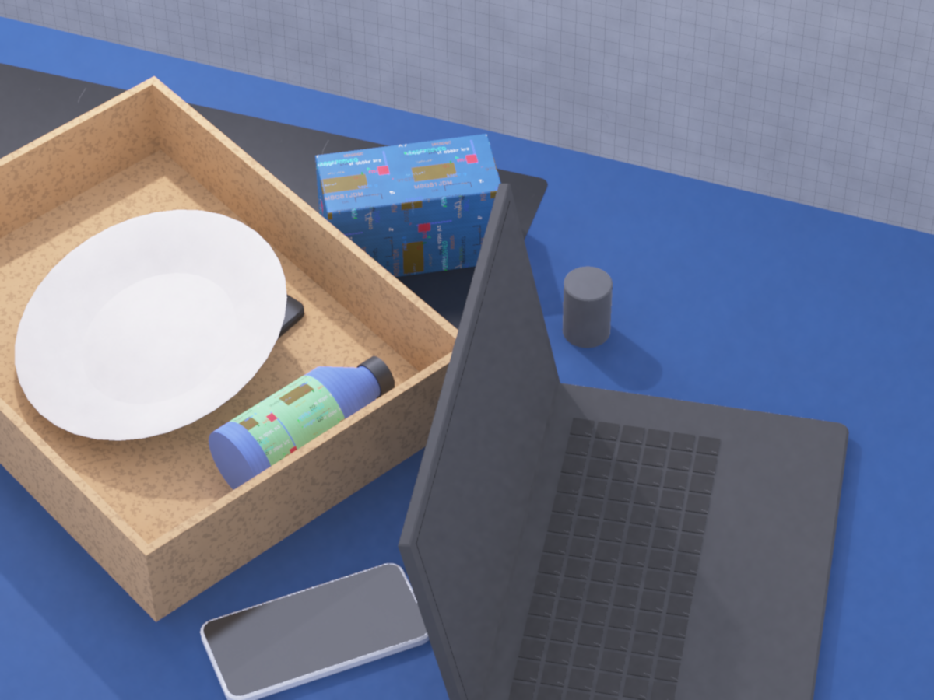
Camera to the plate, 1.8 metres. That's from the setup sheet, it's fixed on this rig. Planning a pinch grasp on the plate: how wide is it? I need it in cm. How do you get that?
Depth ≈ 180.0 cm, as given
Opposite edges: (24, 393), (275, 256)
Size in pixels = sqrt((275 - 24)^2 + (393 - 256)^2) = 286 px
Focal length ≈ 2630 px
Real size = depth * size in pixels / focal length = 180.0 * 286 / 2630 = 19.6 cm
